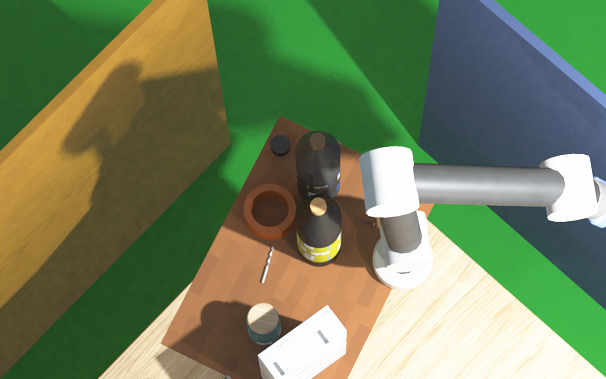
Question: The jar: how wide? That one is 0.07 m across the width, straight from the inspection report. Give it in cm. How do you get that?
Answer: Physical size = 7.0 cm (from the question)
There's nothing to calculate: the width is 7.0 cm.
